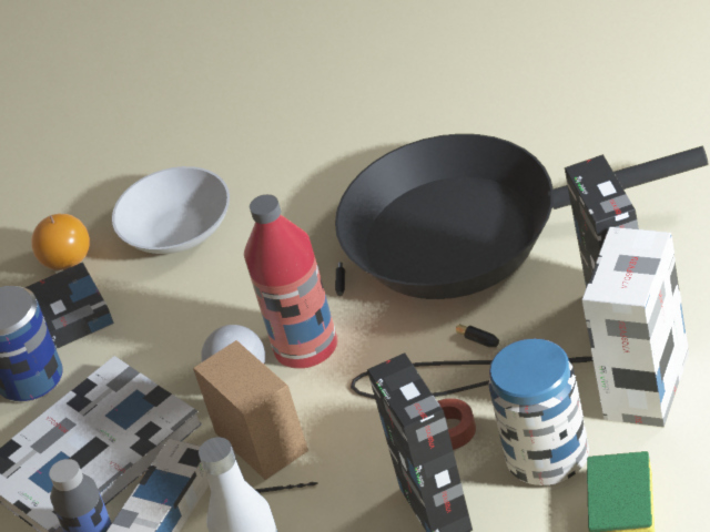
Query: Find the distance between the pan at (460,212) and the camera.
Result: Looks like 2.74 m.
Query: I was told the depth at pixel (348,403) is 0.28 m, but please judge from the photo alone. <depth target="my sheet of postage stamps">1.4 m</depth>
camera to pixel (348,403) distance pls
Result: It's about 2.57 m away.
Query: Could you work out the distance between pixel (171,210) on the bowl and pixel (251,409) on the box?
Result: About 0.45 m apart.
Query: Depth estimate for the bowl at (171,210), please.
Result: About 2.84 m.
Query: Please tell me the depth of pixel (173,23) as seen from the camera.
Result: Somewhere near 3.1 m.
